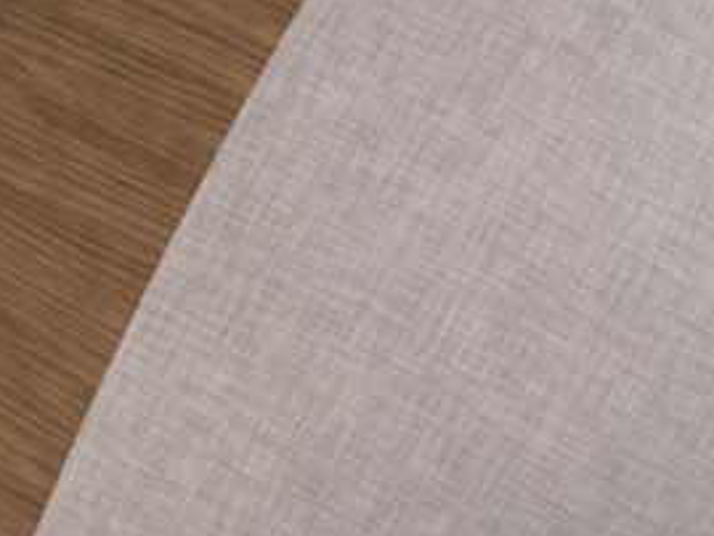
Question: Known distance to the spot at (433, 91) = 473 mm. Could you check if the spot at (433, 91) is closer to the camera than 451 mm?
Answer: no

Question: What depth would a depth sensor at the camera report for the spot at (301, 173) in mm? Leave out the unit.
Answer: 470

